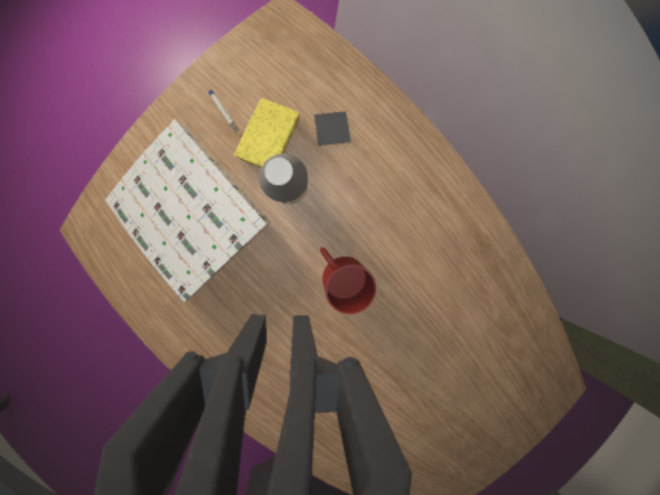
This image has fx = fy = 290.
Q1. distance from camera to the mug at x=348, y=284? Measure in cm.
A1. 52.7

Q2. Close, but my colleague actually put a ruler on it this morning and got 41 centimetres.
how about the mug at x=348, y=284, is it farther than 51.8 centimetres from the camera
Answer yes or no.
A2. no

